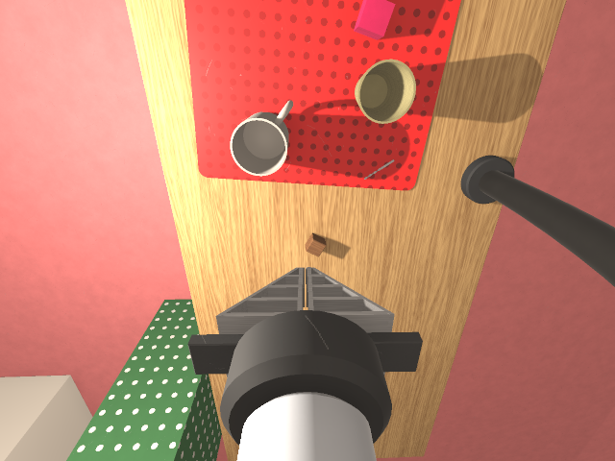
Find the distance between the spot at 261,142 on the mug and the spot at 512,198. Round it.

~42cm

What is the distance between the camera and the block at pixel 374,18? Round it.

41cm.

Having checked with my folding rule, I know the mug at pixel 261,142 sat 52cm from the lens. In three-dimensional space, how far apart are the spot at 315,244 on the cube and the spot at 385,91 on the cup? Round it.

30cm

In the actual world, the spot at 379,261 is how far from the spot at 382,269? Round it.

2cm

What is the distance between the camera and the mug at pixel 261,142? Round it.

52cm.

